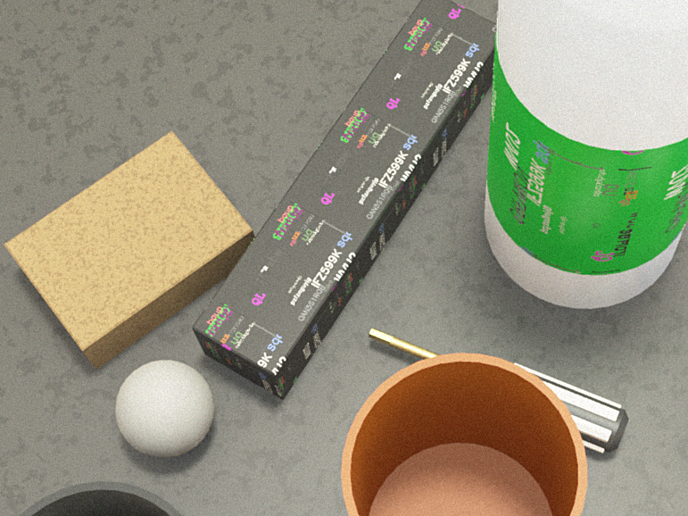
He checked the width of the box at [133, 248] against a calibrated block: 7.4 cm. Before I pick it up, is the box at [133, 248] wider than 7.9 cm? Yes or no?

No

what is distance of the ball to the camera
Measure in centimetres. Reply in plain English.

Depth: 48.8 cm.

